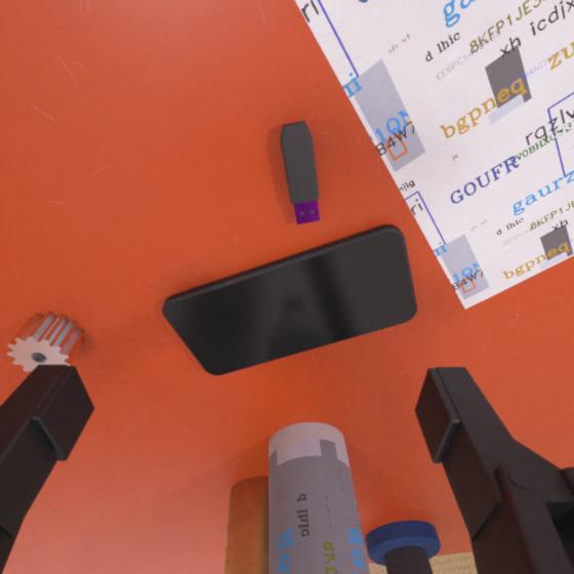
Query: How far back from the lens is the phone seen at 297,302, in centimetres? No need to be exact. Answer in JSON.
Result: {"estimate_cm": 21}
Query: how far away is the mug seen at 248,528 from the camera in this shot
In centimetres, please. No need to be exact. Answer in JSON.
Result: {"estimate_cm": 31}
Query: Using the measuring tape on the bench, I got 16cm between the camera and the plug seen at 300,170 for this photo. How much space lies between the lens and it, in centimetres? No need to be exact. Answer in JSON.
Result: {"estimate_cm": 16}
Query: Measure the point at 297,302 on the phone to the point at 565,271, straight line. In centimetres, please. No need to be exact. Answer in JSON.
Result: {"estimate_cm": 16}
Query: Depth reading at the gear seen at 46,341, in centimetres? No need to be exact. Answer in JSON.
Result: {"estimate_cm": 19}
